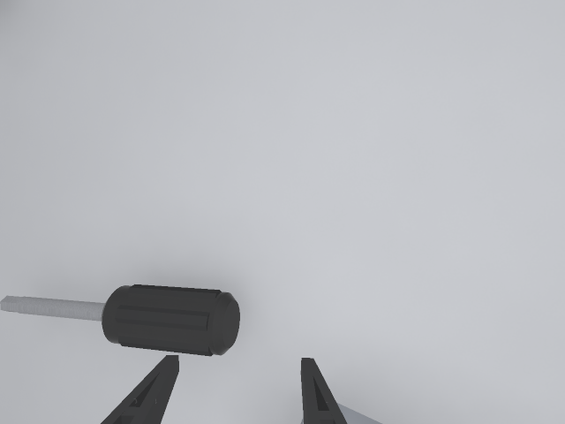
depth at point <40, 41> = 18 cm
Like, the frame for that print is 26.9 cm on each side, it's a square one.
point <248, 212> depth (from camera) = 16.1 cm
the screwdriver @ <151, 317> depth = 14.6 cm
